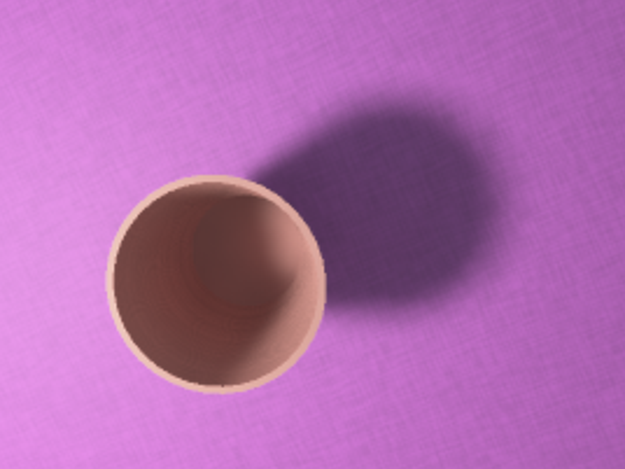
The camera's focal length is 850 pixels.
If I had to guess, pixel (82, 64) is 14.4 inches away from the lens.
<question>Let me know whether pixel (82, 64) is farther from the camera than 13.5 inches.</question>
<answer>yes</answer>
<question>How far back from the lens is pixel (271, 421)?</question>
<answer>approximately 17.5 inches</answer>
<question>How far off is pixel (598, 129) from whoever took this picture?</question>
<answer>approximately 16.3 inches</answer>
